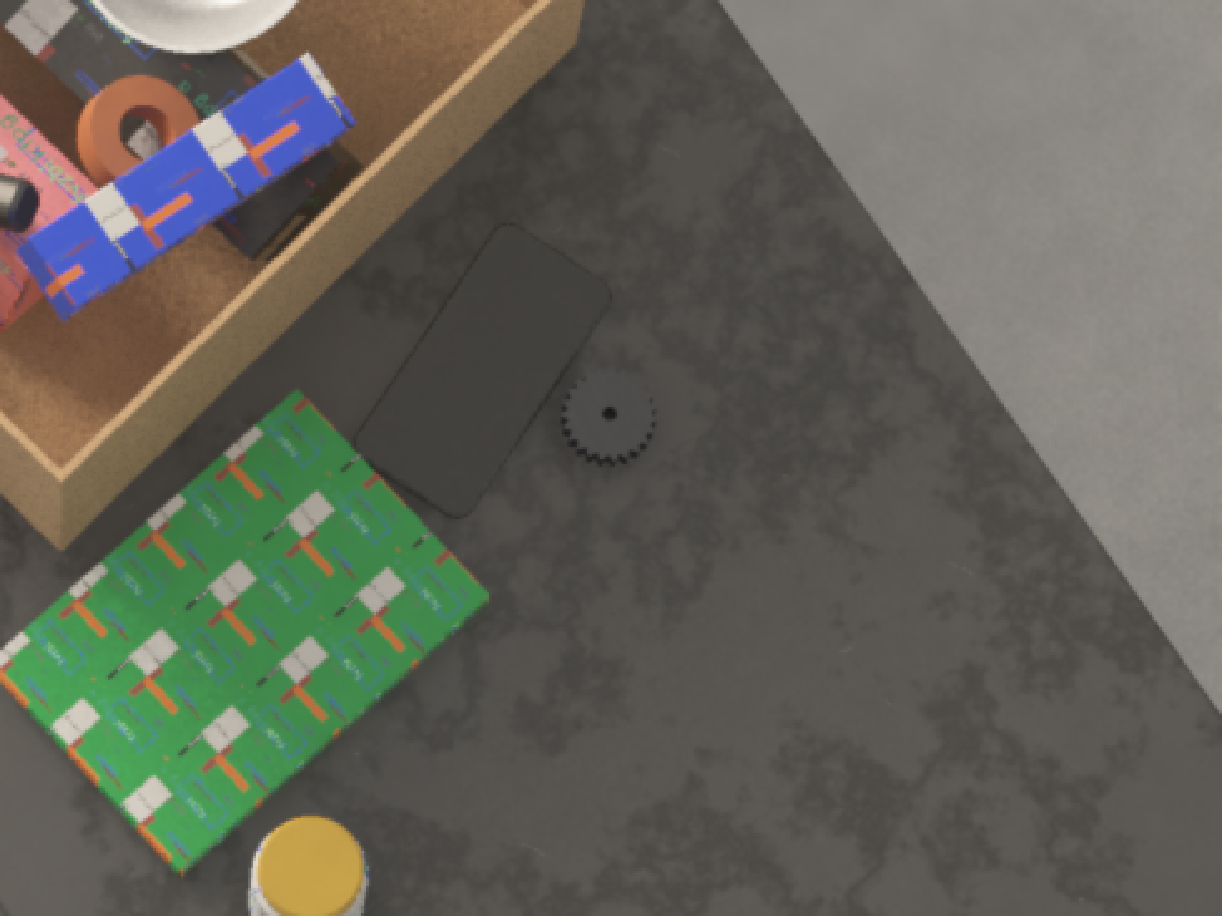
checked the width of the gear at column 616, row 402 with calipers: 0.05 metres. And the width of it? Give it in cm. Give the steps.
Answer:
True span ≈ 5.0 cm (given)
Answer: 5.0 cm
